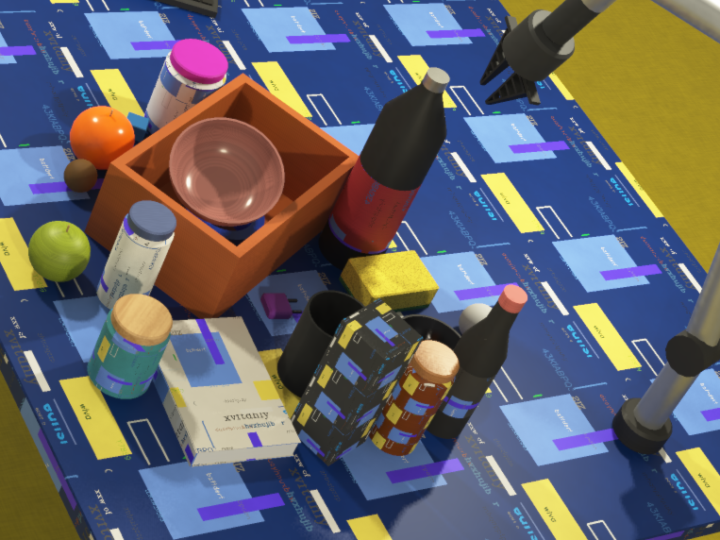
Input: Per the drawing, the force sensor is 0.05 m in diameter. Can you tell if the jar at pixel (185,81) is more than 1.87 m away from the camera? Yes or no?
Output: yes
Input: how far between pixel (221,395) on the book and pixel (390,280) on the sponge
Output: Straight line: 0.34 m.
